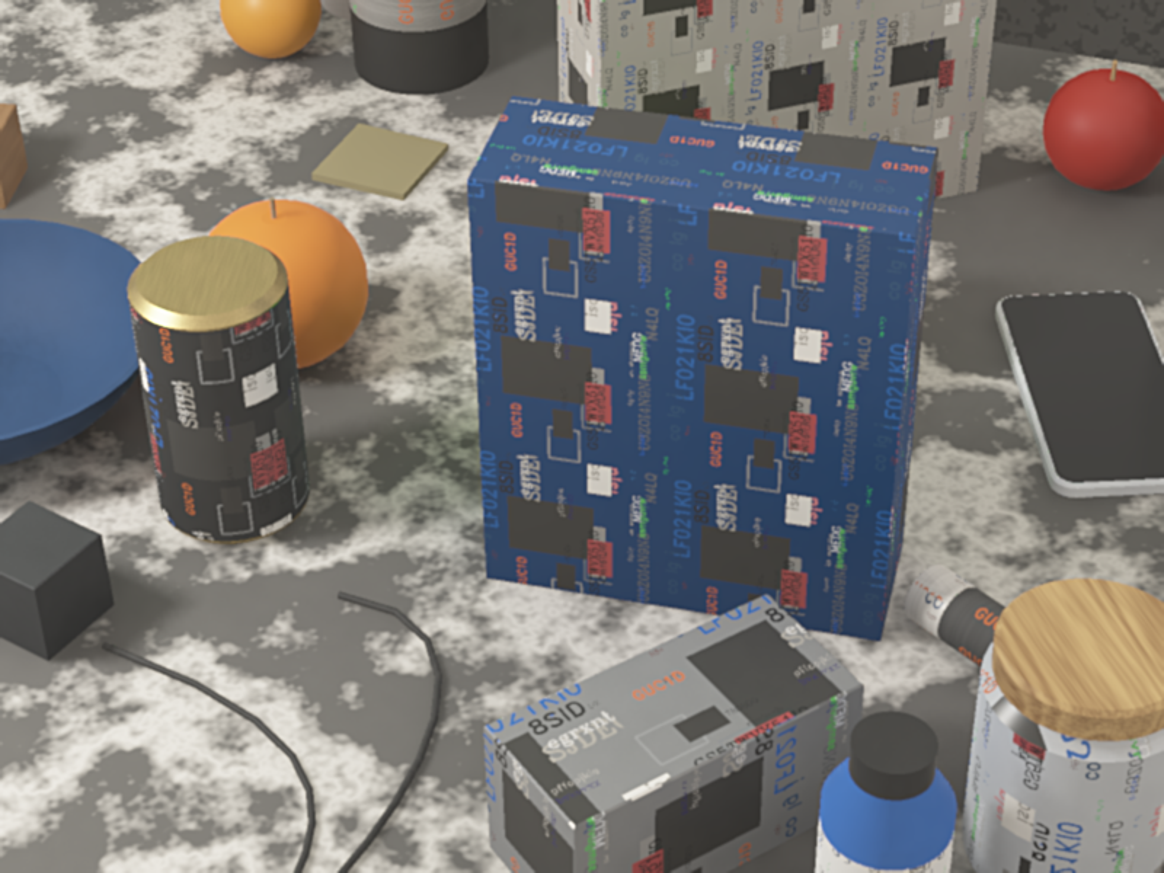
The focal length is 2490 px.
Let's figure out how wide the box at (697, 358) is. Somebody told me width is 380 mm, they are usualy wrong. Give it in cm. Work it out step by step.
Distance from the camera ~ 97.9 cm
Endpoints: (474, 342), (916, 395)
Apparent size = sqrt((916 - 474)**2 + (395 - 342)**2) = 445 px
Actual size = distance from the camera * apparent size / focal length = 97.9 * 445 / 2490 = 17.5 cm
